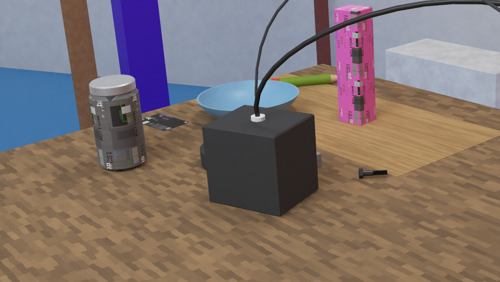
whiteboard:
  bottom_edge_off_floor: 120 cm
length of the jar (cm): 14
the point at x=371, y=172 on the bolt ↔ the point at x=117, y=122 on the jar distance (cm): 37
